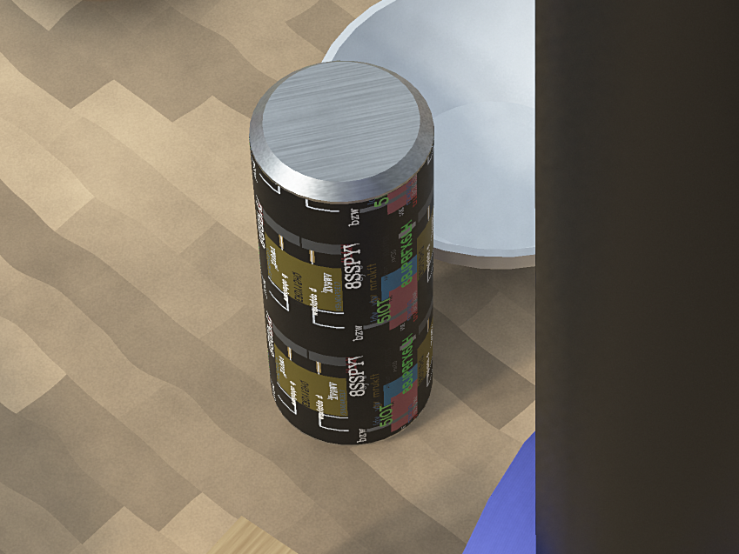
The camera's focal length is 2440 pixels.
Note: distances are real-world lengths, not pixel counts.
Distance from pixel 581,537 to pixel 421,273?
25.3 cm
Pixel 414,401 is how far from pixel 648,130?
42.6 cm
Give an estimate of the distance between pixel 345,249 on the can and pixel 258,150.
3.8 cm
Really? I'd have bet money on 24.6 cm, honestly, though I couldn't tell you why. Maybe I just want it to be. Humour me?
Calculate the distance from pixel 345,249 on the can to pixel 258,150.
3.8 cm
